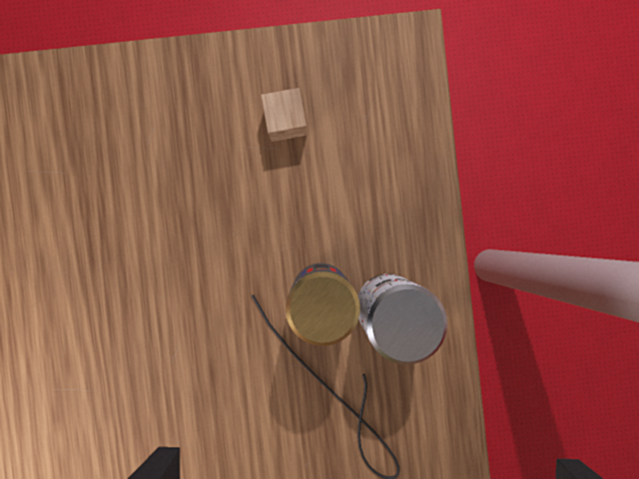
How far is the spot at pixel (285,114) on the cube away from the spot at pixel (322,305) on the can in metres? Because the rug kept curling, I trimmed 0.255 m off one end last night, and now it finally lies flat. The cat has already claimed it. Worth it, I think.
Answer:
0.21 m
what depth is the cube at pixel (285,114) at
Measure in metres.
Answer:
0.449 m
